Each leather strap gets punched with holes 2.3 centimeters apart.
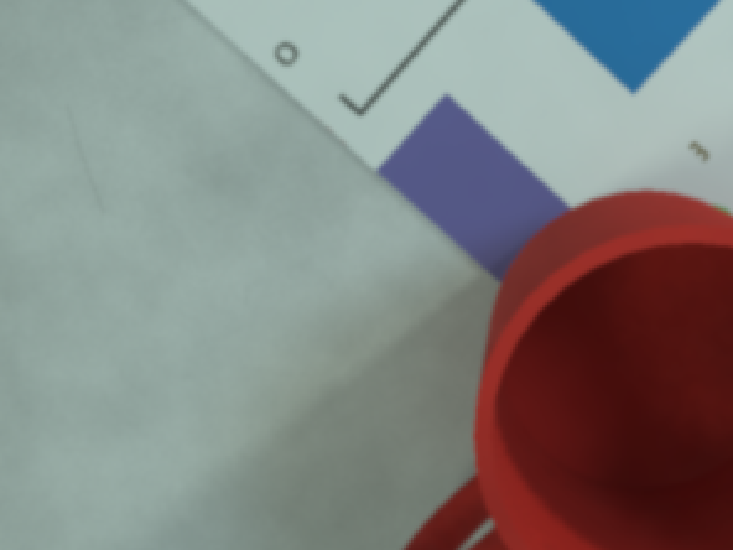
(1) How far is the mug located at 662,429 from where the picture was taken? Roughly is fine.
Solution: 26 centimeters
